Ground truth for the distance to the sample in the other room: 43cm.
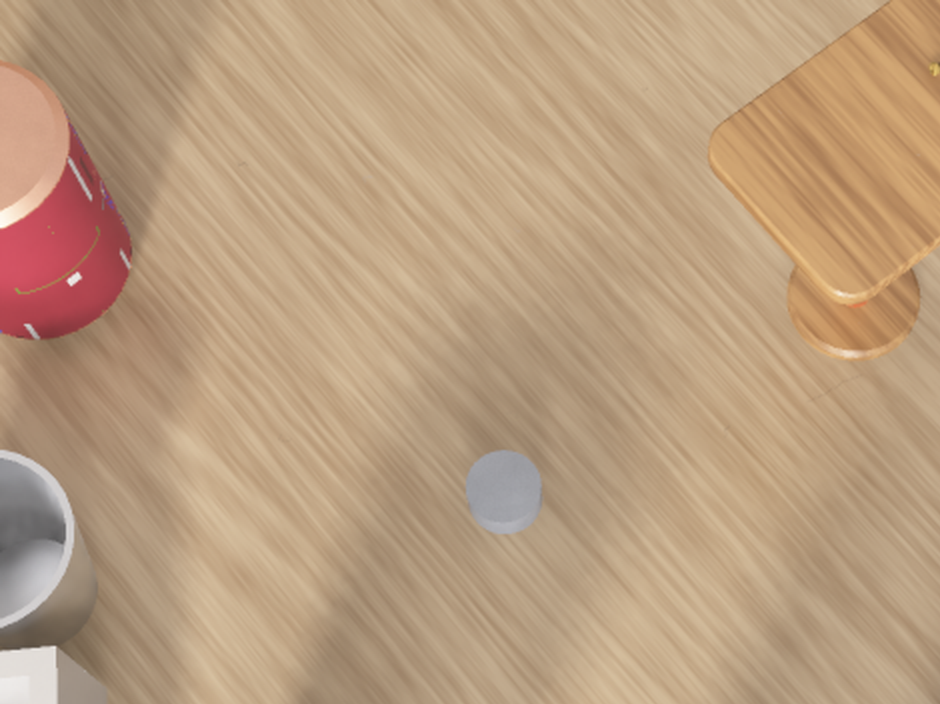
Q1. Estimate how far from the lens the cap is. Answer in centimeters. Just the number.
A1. 77.1

